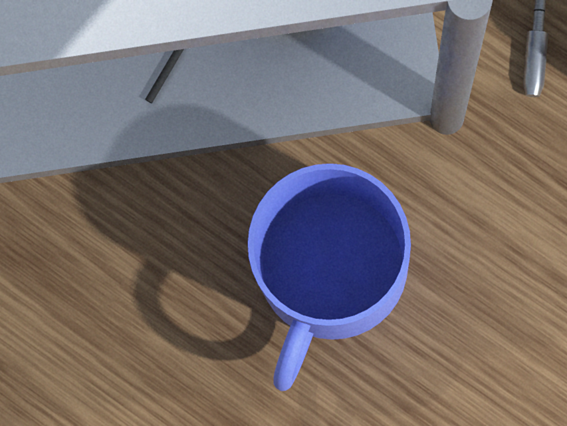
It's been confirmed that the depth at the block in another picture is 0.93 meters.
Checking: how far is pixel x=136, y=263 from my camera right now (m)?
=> 1.166
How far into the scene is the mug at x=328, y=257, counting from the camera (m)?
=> 1.158
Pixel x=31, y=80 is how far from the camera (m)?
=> 1.166
